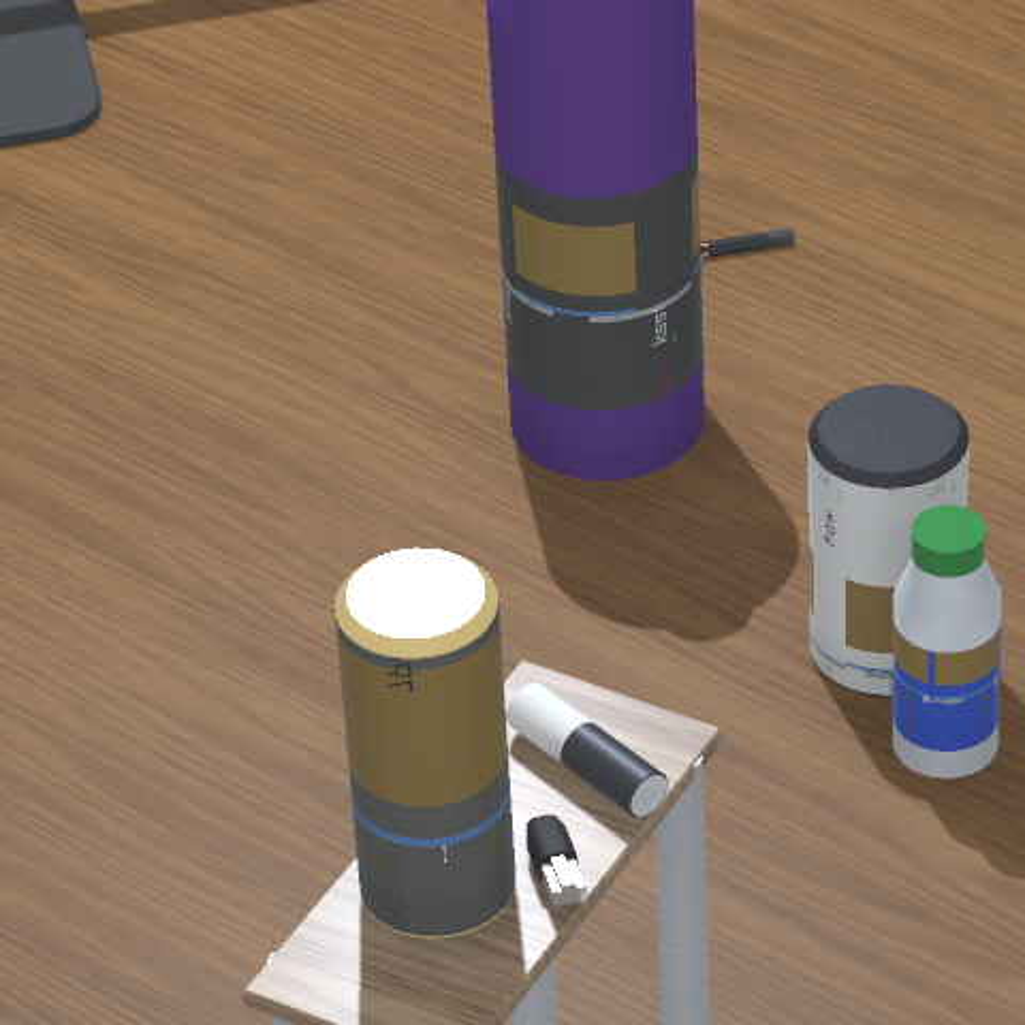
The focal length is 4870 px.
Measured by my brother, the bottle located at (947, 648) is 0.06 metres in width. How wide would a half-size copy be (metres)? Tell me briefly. It works out to 0.03 metres.
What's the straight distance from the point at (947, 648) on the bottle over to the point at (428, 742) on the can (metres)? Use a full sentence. As the crow flies, the point at (947, 648) on the bottle to the point at (428, 742) on the can is 0.6 metres.
